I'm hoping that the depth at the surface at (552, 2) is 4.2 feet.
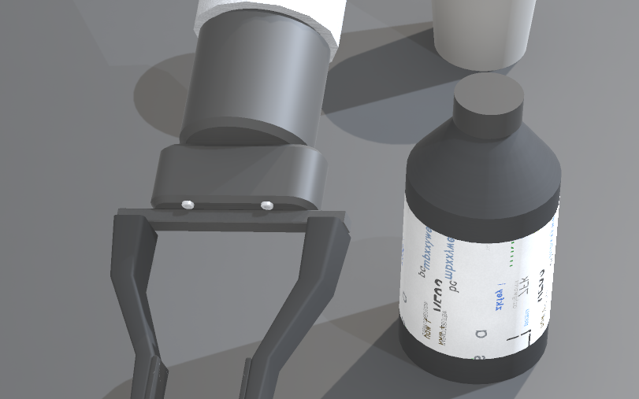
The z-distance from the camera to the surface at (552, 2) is 5.8 feet.
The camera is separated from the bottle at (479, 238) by 4.9 feet.
